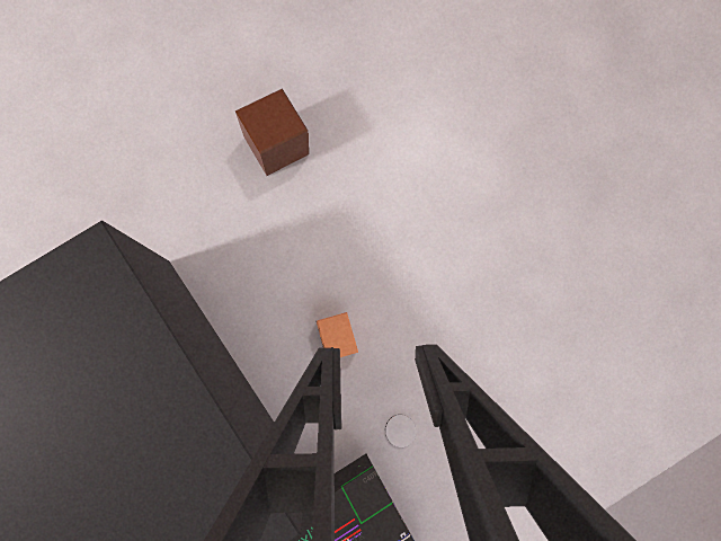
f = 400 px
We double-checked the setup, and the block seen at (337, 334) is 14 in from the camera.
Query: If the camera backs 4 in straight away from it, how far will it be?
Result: 18 in
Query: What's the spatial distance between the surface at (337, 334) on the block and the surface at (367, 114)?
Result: 9.2 in
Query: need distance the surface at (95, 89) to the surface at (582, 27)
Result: 21.2 in
